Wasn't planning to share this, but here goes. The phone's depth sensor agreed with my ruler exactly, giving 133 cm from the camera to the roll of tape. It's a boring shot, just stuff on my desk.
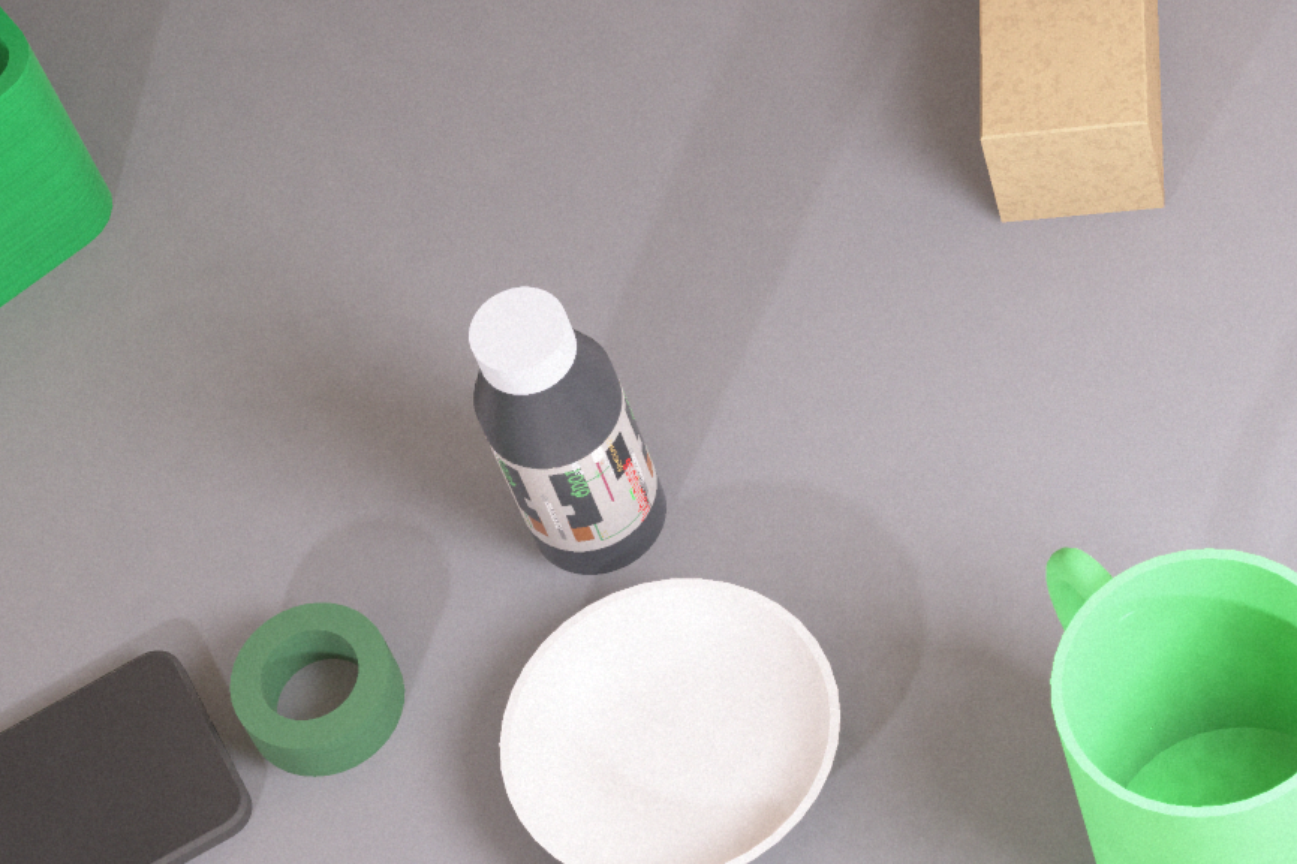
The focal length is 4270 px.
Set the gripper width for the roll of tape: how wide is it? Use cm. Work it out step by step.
Distance = 133.0 cm (from the question)
Opposite edges: (248, 731), (388, 647)
Span in the image = √((388 - 248)² + (731 - 647)²) = 163 px
Actual span = distance × span in the image / focal length = 133.0 × 163 / 4270 = 5.1 cm
